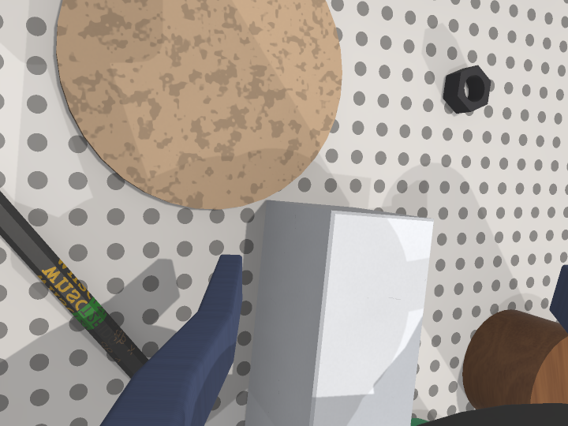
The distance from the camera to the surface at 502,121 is 22.2 cm.
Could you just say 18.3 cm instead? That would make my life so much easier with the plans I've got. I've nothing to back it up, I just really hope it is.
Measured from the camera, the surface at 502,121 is 22.2 cm away.
